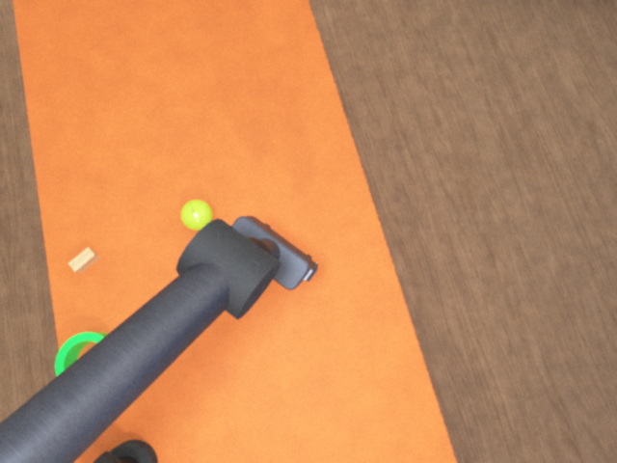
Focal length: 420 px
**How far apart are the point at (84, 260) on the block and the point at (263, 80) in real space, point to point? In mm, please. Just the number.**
543

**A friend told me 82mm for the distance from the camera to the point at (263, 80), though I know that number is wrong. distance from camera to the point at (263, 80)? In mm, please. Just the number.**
961

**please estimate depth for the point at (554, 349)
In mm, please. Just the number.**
1554

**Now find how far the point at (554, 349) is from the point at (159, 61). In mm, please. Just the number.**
1612

